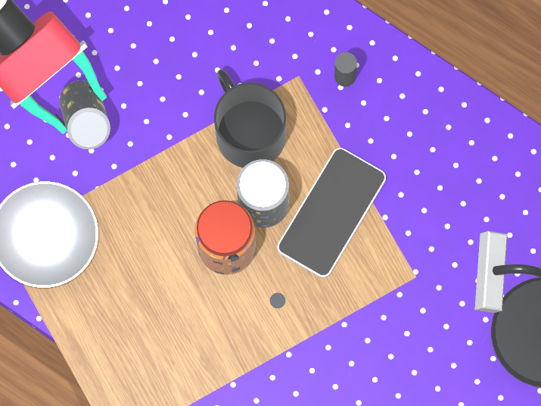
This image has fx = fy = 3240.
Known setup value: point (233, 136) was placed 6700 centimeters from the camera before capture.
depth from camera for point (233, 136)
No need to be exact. It looks closer to 420 centimeters, so I'd double-check that 6700 centimeters.
